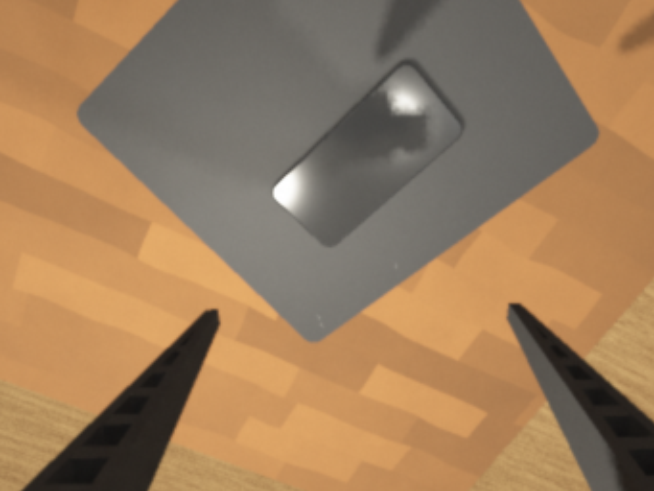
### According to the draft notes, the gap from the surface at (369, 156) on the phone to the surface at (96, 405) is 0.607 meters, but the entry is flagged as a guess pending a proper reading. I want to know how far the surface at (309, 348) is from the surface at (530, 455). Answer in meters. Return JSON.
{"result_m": 1.512}

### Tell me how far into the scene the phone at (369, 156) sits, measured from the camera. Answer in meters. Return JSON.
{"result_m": 0.329}

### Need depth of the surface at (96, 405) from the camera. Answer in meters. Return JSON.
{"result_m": 0.448}

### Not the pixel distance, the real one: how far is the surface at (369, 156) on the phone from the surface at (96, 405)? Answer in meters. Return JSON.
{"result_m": 0.355}

